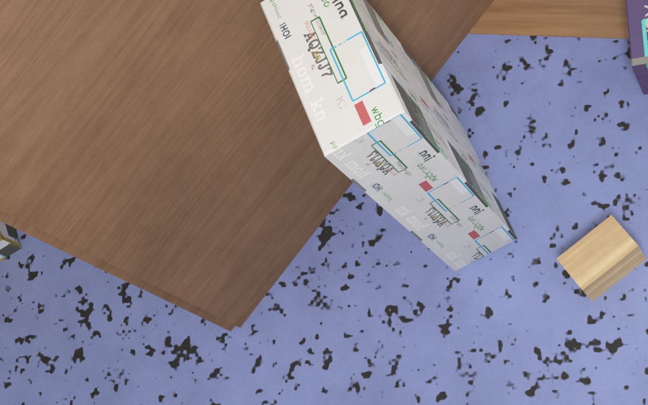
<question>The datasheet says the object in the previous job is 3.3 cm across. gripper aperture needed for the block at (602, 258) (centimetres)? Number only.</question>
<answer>3.5</answer>
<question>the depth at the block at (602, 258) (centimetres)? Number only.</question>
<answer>62</answer>
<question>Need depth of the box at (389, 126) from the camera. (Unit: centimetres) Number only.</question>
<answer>51.3</answer>
